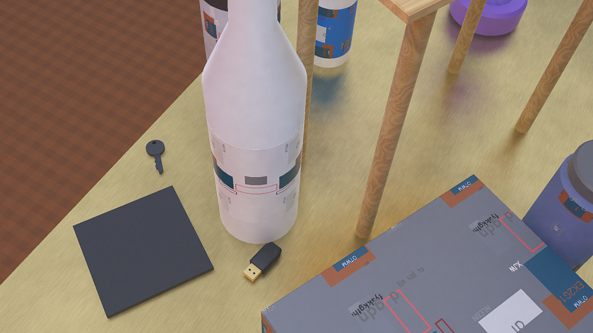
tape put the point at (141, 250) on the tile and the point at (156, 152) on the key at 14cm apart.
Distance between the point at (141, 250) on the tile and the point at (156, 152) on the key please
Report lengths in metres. I'll go with the given 0.14 metres.
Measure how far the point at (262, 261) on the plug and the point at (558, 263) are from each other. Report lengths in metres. I get 0.31 metres.
